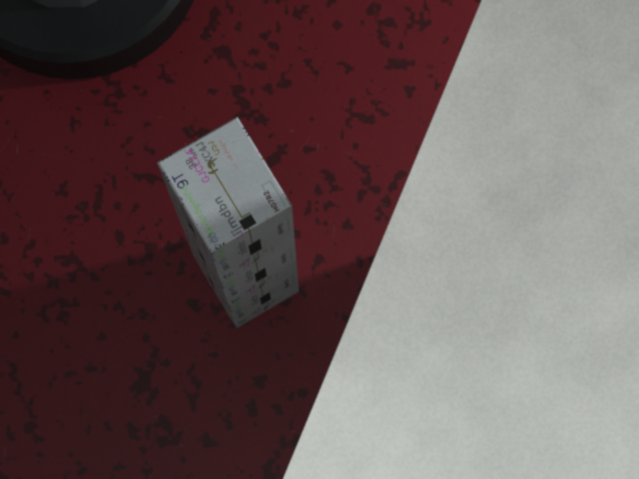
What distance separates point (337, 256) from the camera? It's roughly 817 millimeters from the lens.
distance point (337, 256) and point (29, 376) roughly 179 millimeters
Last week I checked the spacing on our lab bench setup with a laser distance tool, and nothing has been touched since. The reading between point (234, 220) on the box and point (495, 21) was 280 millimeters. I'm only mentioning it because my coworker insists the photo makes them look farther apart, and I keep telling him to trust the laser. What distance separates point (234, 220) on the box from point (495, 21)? Based on your figure, 280 millimeters.
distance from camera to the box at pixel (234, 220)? It's 625 millimeters away.
